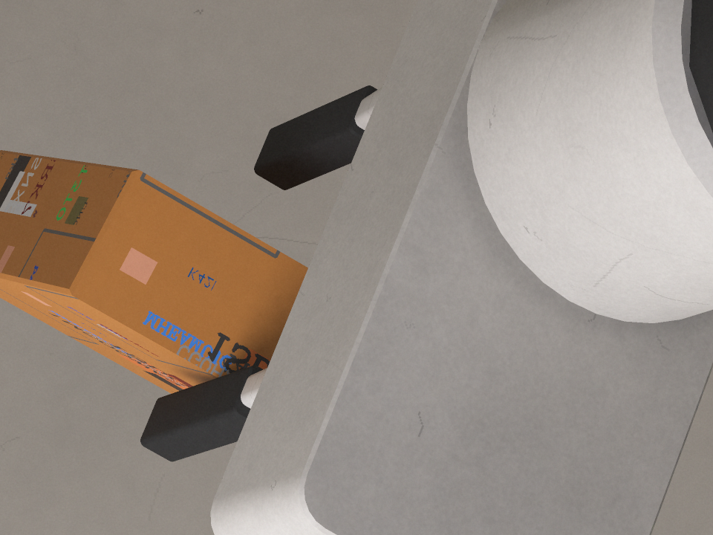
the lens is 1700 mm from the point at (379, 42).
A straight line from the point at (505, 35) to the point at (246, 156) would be 842 mm long.
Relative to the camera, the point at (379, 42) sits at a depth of 1700 mm.
